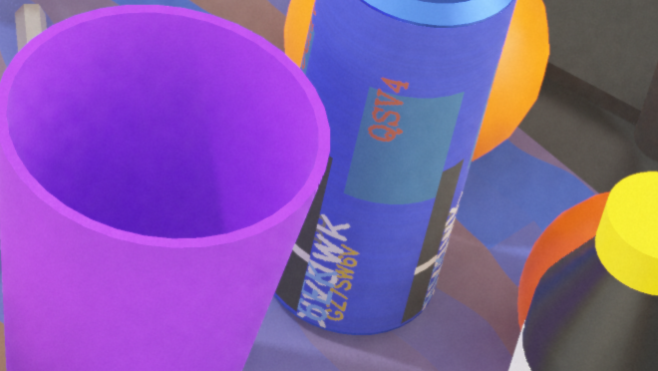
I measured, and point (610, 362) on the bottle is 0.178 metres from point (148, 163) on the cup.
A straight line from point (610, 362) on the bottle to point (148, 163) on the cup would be 0.178 metres long.
